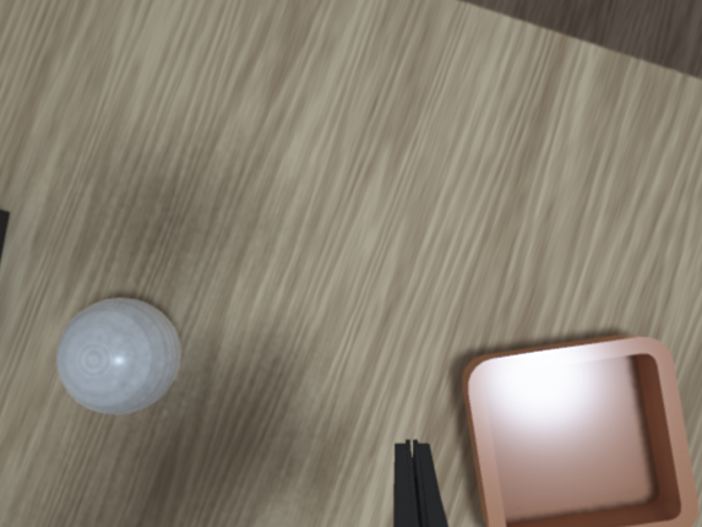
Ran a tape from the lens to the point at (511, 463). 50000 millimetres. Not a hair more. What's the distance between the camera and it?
That 50000 millimetres doesn't fit this picture. I'd estimate 316 millimetres.

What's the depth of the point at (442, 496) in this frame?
320 millimetres

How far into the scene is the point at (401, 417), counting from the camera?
325 millimetres

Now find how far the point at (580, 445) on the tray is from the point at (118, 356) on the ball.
226 millimetres

